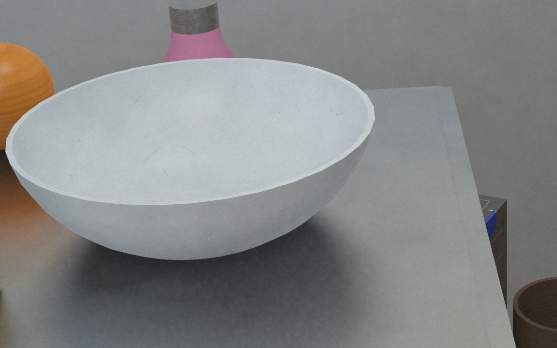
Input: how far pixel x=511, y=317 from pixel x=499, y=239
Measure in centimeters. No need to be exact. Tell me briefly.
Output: approx 49 cm
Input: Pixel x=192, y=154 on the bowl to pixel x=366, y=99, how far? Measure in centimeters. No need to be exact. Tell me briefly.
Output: Roughly 11 cm in a straight line.
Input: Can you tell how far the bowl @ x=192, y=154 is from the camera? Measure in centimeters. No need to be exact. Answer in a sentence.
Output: The camera is 70 cm from the bowl @ x=192, y=154.
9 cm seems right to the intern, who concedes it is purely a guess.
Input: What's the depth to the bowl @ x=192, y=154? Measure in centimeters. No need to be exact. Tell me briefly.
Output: 70 cm, roughly.
